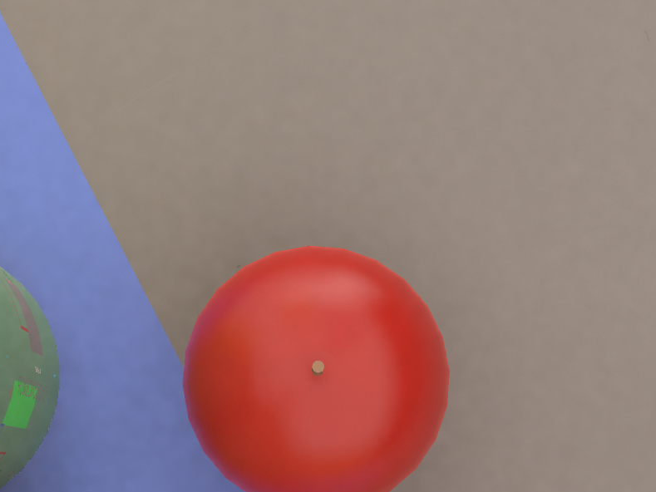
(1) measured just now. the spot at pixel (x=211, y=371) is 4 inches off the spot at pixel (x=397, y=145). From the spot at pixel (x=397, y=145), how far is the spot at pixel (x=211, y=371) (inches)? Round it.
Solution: Taking depth into account, the spot at pixel (x=397, y=145) and the spot at pixel (x=211, y=371) are 4 inches apart.
